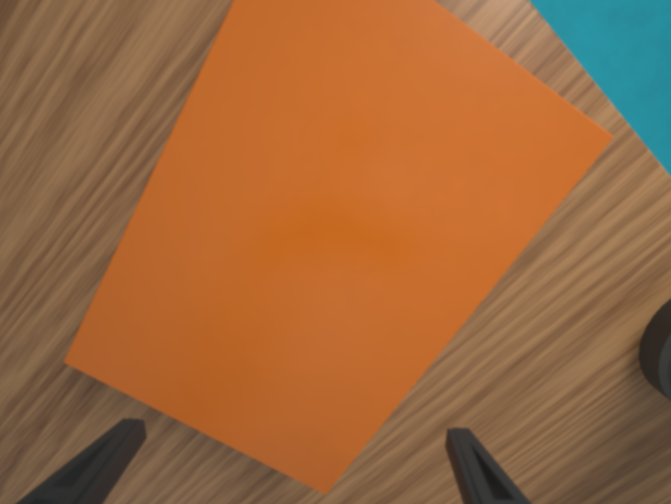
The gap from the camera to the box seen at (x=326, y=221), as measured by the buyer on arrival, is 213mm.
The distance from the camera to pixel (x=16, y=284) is 308mm.
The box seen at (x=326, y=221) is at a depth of 213mm.
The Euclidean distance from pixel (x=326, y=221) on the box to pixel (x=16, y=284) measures 271mm.
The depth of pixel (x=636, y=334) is 301mm.
